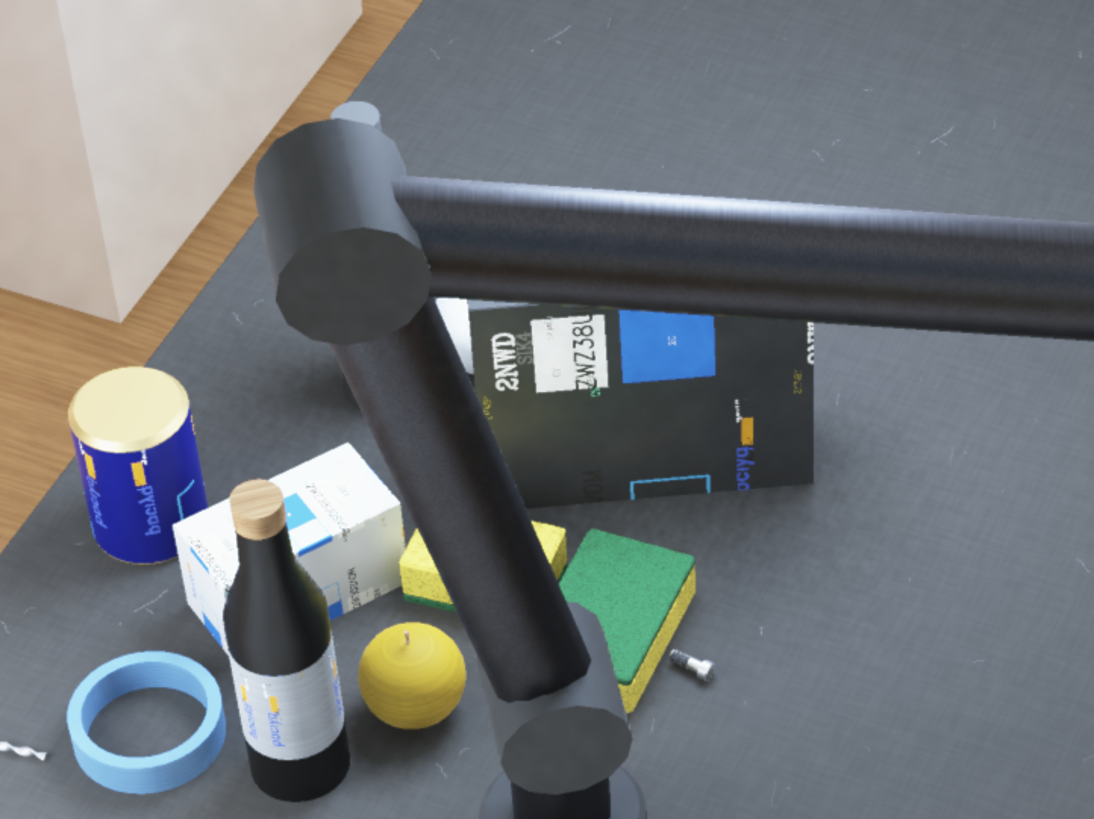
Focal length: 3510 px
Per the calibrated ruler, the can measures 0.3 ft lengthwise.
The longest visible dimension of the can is 0.3 ft.
